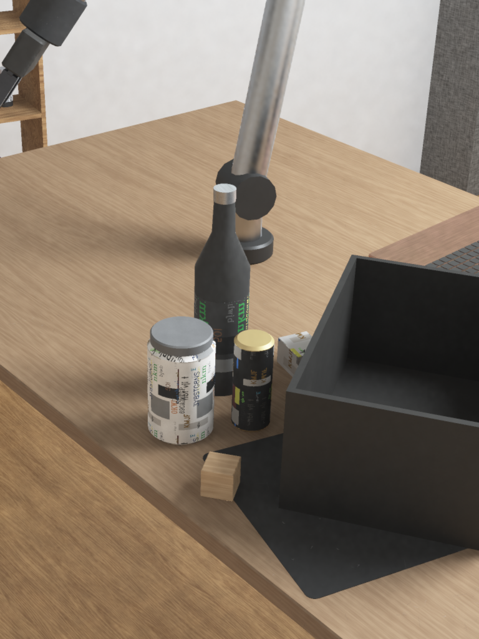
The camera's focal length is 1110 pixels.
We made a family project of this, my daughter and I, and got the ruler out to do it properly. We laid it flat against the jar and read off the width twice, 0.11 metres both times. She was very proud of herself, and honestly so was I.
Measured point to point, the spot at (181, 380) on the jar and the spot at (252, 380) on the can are 0.13 metres apart.
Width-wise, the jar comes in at 0.11 metres.
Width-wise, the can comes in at 0.07 metres.
